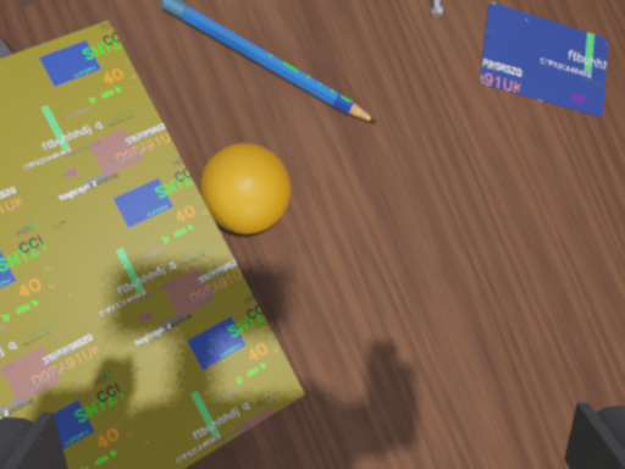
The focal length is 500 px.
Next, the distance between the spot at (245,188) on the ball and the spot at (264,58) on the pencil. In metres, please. 0.086 meters
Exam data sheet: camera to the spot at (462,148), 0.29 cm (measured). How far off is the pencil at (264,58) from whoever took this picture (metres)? 0.262 meters
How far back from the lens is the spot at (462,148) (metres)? Roughly 0.29 meters. The 0.29 cm figure must have the wrong number or unit.
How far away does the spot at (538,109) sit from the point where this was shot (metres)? 0.305 meters
